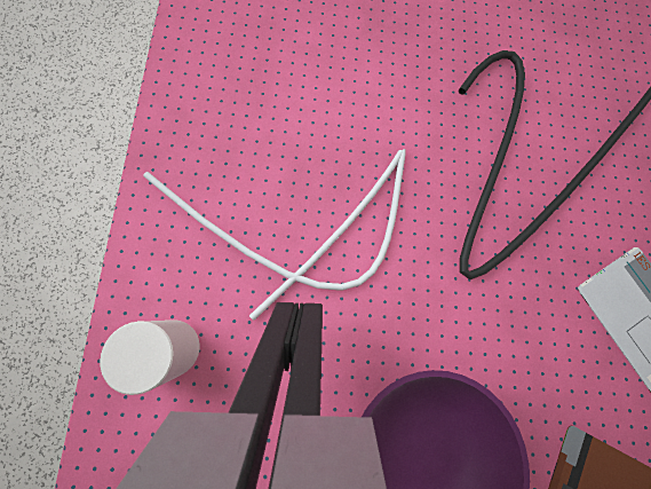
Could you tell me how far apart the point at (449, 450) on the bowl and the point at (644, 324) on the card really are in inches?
approx 5.8 inches

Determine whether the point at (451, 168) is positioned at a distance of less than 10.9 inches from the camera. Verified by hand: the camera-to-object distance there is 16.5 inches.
Nope

